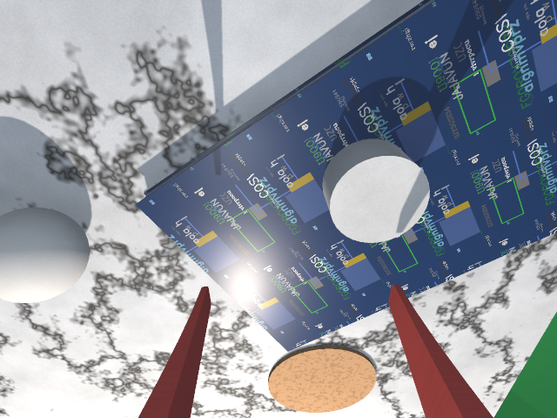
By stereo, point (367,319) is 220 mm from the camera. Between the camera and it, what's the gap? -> 220 mm.
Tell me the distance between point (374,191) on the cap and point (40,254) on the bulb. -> Around 145 mm.
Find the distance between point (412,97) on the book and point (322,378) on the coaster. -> Around 211 mm.
